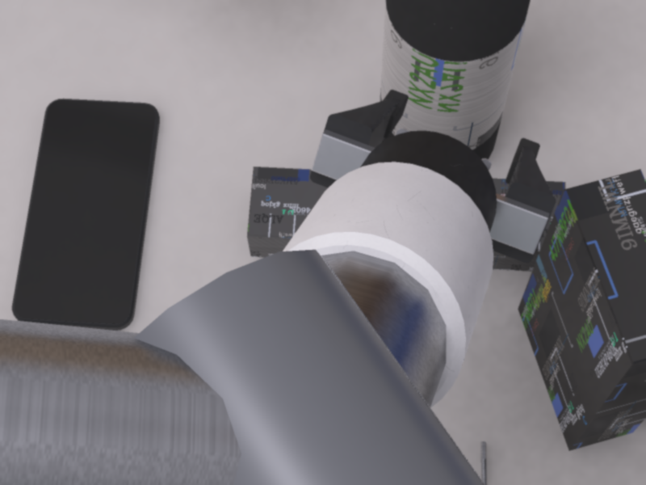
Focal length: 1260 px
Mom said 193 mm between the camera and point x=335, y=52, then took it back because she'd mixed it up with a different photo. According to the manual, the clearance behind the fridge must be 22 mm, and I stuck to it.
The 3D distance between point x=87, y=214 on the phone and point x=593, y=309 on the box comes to 331 mm.
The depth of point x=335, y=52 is 833 mm.
